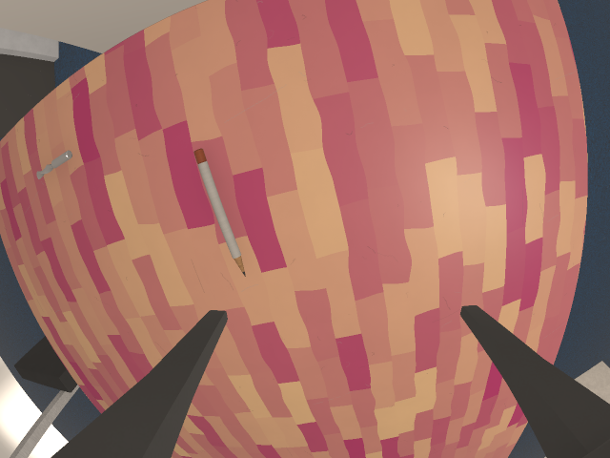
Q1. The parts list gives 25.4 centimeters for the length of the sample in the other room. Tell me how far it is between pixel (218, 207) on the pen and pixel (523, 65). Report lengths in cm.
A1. approximately 33.8 centimeters

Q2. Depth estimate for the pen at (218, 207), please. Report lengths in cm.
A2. approximately 24.5 centimeters

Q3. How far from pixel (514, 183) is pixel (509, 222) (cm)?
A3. approximately 4.2 centimeters

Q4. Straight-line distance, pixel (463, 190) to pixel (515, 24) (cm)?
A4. approximately 19.7 centimeters

